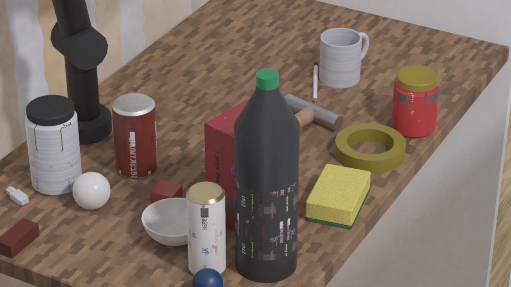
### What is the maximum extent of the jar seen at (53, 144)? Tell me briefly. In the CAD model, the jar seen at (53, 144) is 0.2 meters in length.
0.2 meters.

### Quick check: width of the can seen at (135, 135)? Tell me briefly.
0.08 meters

